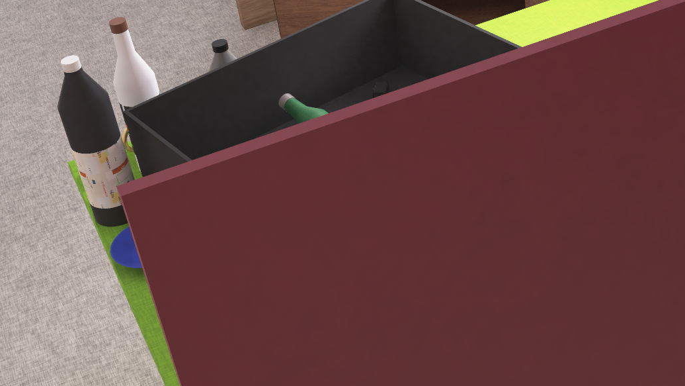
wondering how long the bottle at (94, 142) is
about 0.32 m
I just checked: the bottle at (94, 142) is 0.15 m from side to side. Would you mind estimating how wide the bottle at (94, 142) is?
0.15 m
